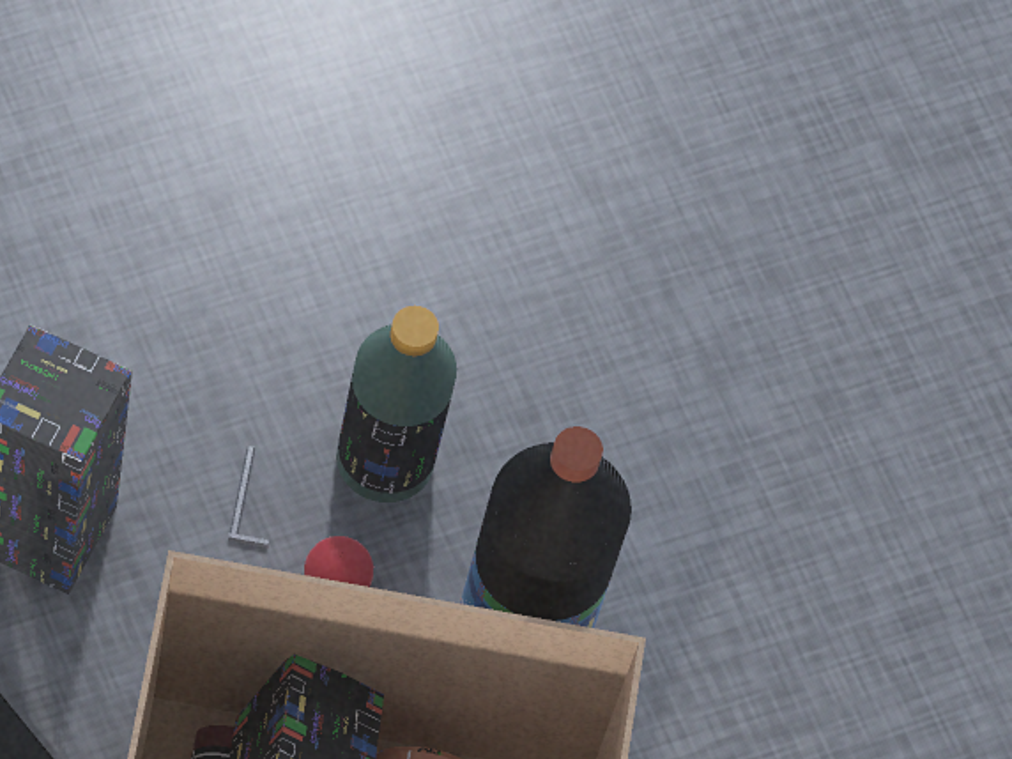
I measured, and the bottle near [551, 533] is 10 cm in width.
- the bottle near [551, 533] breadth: 10 cm
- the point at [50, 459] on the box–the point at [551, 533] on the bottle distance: 38 cm
